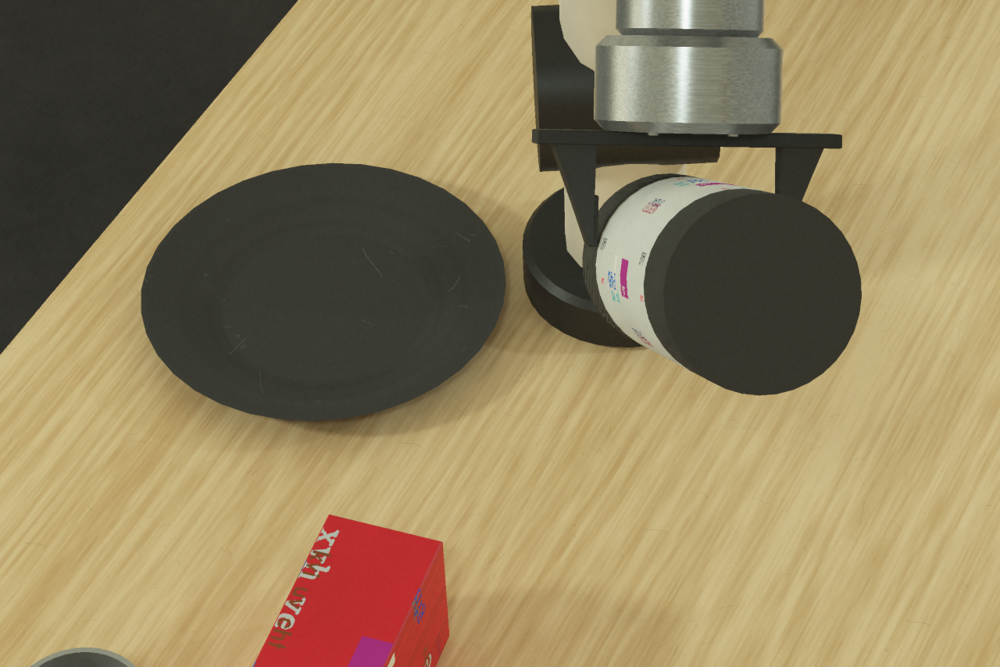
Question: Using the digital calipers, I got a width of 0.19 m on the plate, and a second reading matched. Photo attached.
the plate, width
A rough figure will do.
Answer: 0.19 m wide.

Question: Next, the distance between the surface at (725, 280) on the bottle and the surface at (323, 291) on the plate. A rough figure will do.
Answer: Straight line: 0.61 m.

